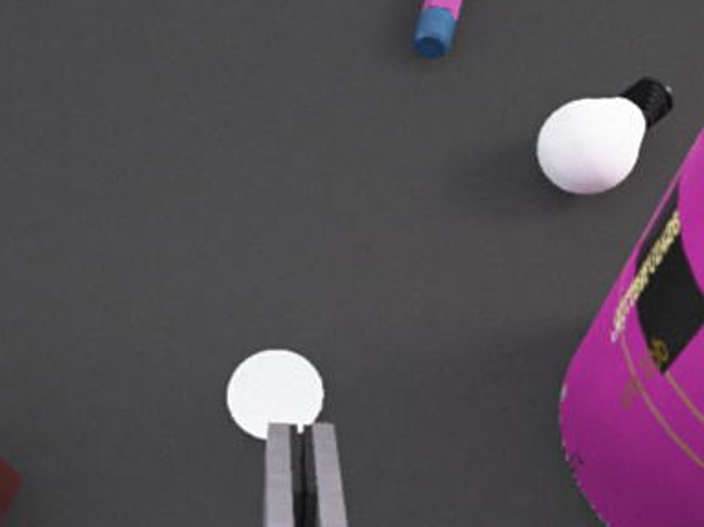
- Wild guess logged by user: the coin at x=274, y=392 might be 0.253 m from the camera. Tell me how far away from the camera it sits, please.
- about 0.199 m
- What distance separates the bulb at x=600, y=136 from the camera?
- about 0.212 m
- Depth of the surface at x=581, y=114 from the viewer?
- about 0.215 m
